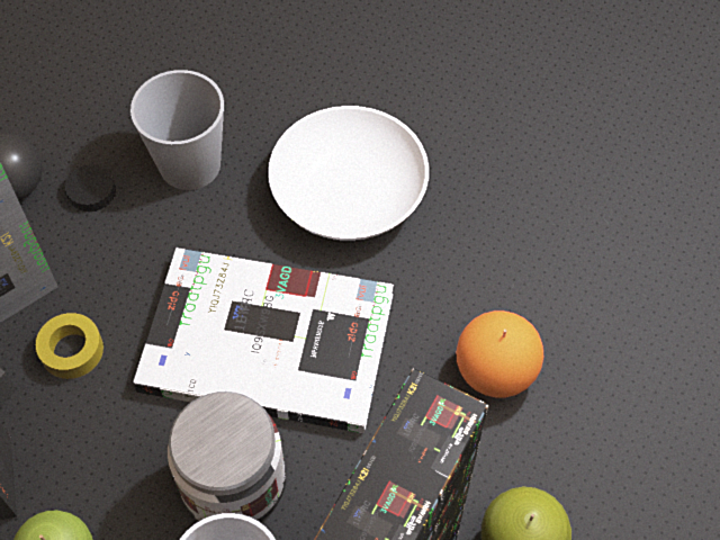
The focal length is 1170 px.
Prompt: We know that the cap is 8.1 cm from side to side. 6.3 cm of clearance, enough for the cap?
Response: no

